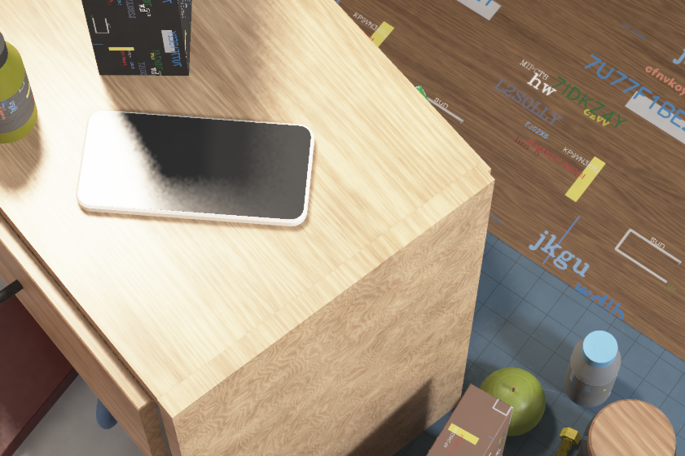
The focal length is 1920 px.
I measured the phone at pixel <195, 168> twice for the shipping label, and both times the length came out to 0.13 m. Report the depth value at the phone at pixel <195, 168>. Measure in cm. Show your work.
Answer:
True size ≈ 13.0 cm (given)
Endpoints: (81, 159), (310, 176)
Size in pixels = √((310 − 81)² + (176 − 159)²) = 230 px
Depth = focal length × true size / size in pixels = 1920 × 13.0 / 230 = 108.5 cm
